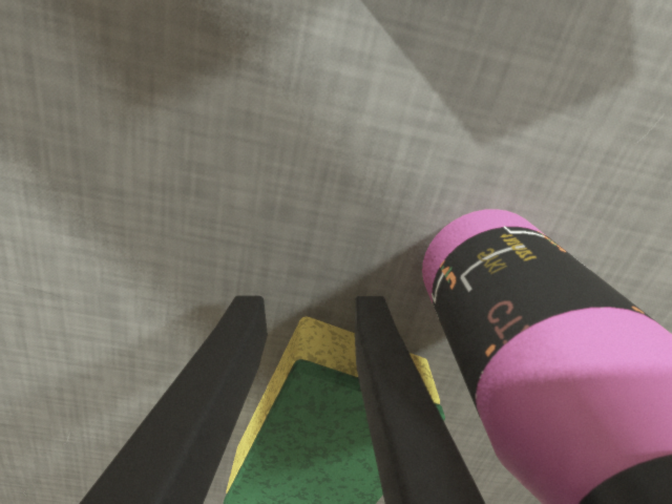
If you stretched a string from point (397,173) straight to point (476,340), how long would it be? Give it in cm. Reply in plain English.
Point (397,173) and point (476,340) are 5.7 centimetres apart.
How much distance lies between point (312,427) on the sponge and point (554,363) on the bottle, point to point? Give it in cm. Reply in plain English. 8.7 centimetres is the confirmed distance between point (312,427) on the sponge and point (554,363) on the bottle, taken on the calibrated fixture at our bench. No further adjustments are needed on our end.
Going straight from point (312,427) on the sponge to point (554,363) on the bottle covers 8.7 centimetres.
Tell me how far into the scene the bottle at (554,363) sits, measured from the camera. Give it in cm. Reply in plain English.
The z-distance from the camera to the bottle at (554,363) is 6.6 centimetres.
